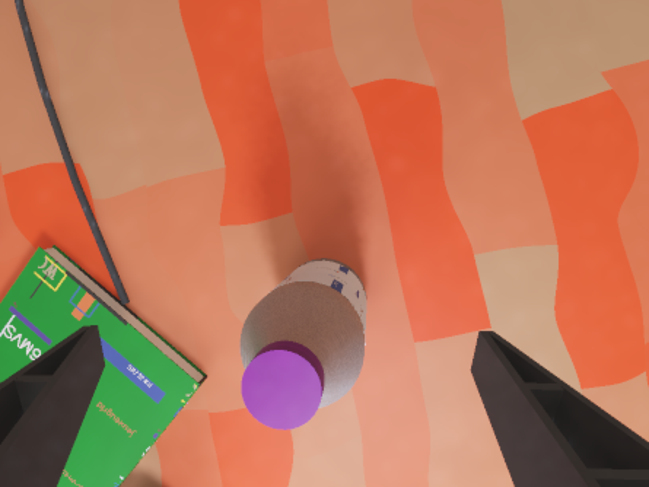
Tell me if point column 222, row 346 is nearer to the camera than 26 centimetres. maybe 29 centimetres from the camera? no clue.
Nope

